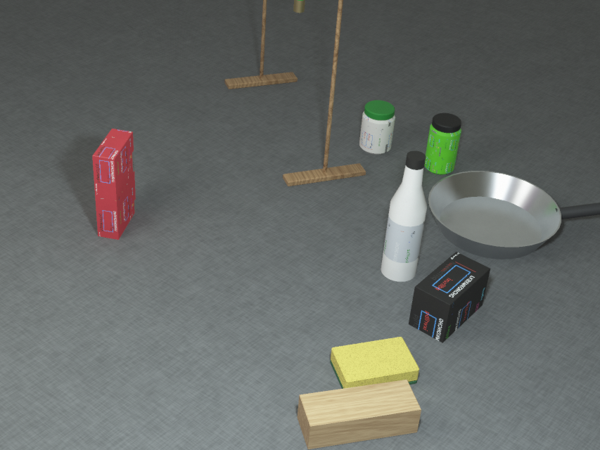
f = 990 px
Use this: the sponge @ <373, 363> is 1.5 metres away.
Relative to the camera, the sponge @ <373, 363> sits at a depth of 1.5 metres.
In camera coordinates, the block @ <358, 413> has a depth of 1.4 metres.
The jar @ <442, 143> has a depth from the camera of 2 metres.
